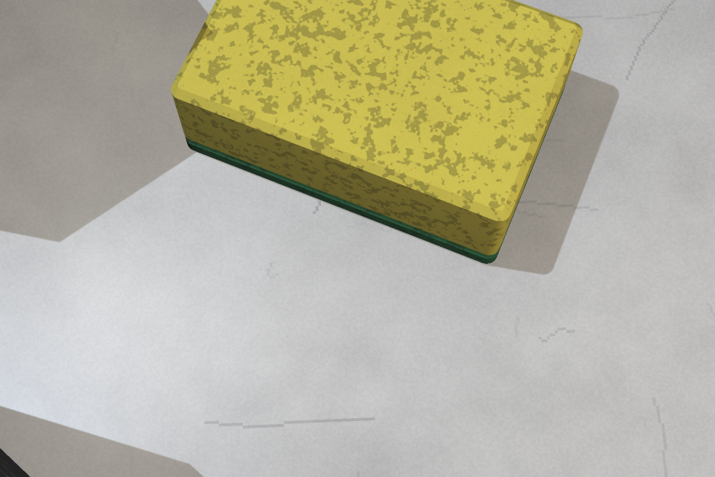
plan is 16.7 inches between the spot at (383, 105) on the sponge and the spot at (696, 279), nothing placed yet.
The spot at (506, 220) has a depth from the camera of 12.1 inches.
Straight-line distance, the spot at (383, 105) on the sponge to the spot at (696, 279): 3.8 inches.
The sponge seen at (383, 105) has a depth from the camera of 12.4 inches.
